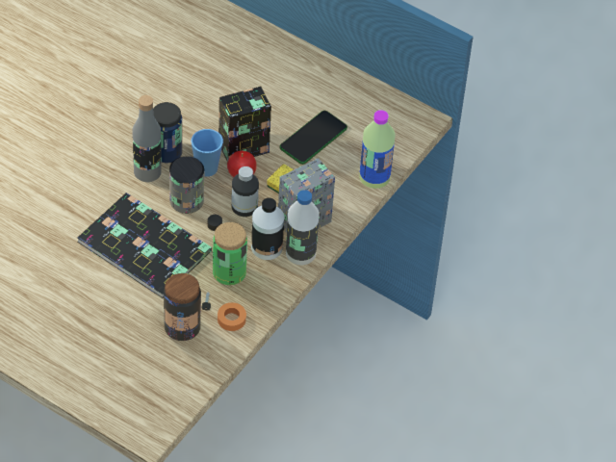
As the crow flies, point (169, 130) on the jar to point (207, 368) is 0.56 m.
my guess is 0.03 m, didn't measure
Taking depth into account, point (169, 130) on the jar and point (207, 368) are 0.56 m apart.
